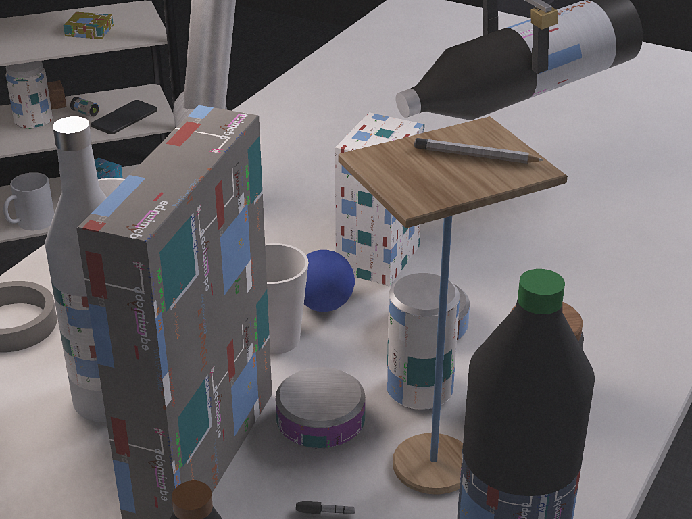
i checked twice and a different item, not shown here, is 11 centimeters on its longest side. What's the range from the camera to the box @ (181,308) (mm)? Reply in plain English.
About 899 millimetres from the camera.
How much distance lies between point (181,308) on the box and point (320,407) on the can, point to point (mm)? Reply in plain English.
235 millimetres
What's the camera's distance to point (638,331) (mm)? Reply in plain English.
Depth: 1236 millimetres.
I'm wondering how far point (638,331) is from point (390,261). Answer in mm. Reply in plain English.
They're about 275 millimetres apart.
